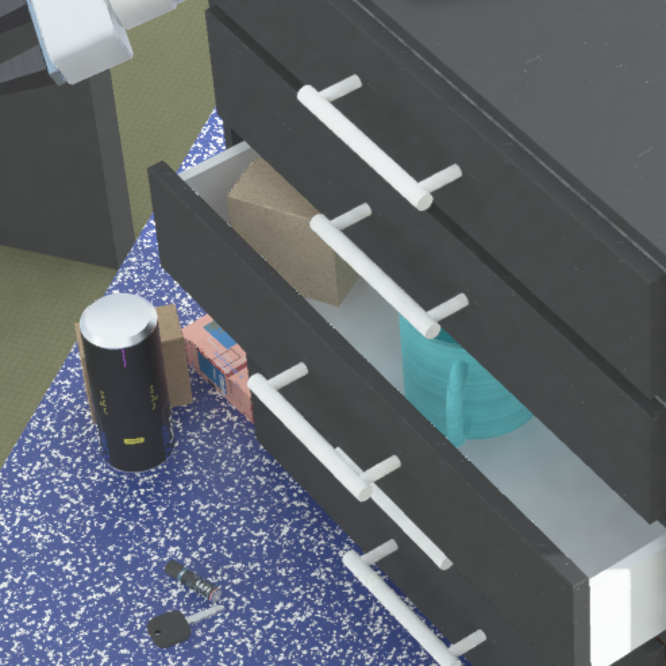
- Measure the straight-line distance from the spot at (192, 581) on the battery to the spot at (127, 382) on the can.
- About 0.14 metres.
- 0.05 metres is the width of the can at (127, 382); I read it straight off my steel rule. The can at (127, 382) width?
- 0.05 metres wide.
